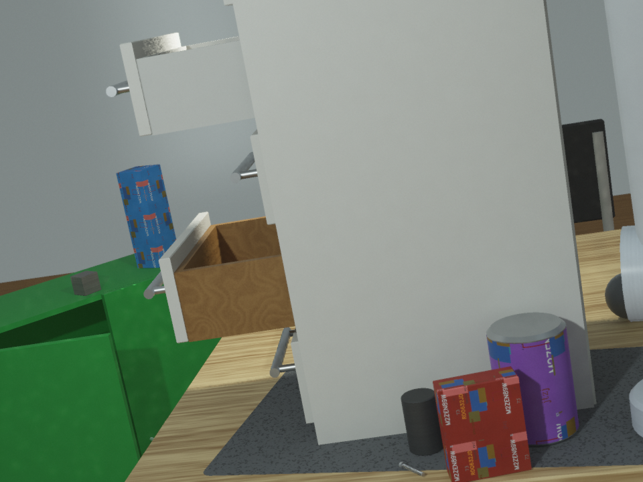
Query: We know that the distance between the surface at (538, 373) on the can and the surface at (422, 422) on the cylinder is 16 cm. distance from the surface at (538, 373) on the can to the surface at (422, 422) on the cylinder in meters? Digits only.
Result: 0.16
